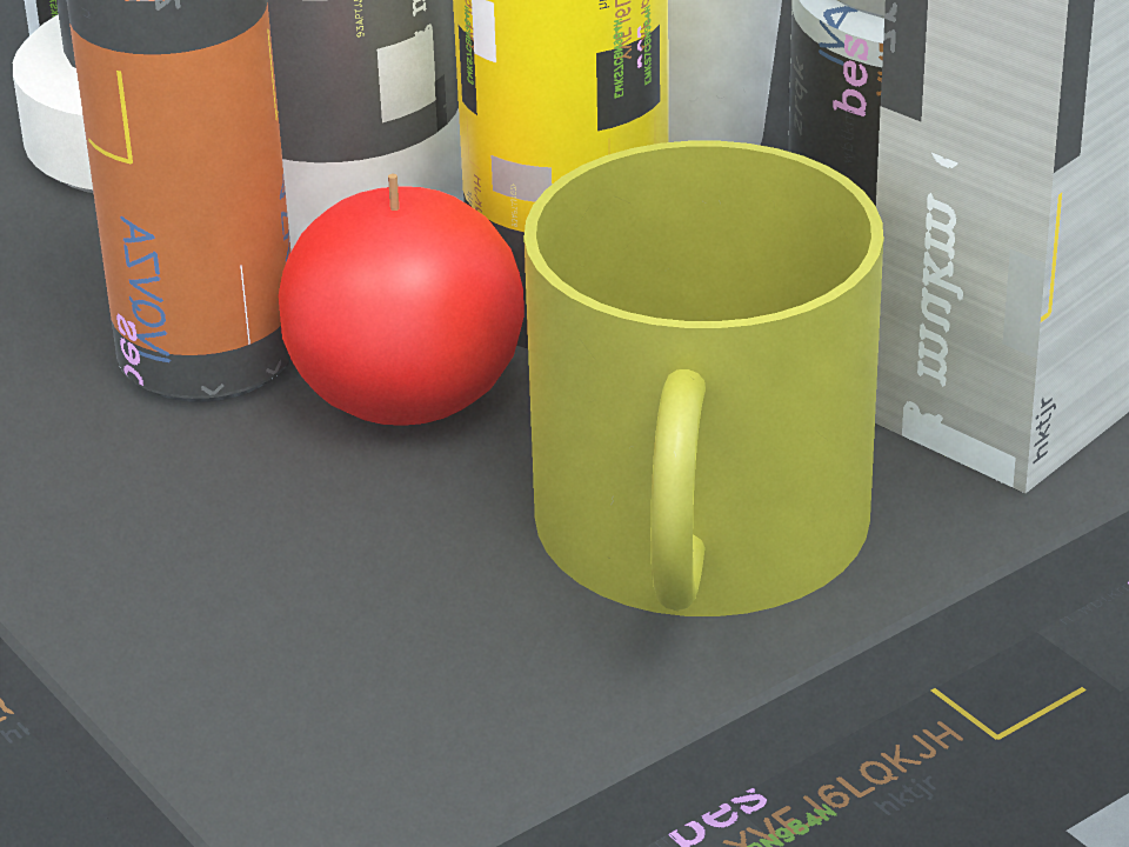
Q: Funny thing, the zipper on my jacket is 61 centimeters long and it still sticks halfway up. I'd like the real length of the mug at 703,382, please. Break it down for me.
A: Distance ≈ 73.2 cm
Edges: (703, 141), (703, 615)
Span in pixels = 615 − 141 = 474 px
Focal length ≈ 2820 px
Actual span = distance × span in pixels ÷ focal length = 73.2 × 474 ÷ 2820 = 12.3 cm
